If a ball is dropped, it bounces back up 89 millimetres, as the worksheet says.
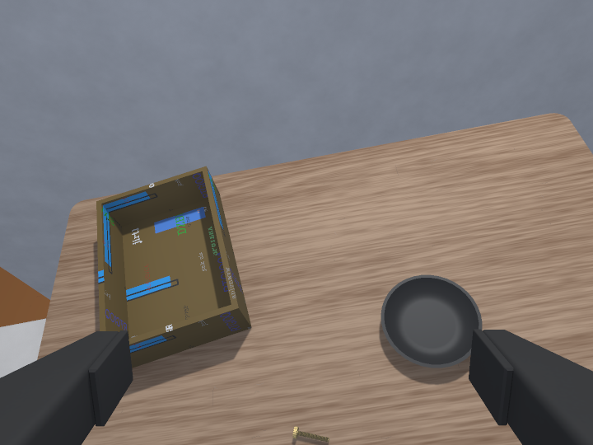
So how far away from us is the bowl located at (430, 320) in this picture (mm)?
418 millimetres
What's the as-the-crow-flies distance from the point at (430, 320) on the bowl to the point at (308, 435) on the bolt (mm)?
152 millimetres
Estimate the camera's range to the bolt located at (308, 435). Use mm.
378 millimetres
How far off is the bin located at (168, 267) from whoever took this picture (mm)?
497 millimetres
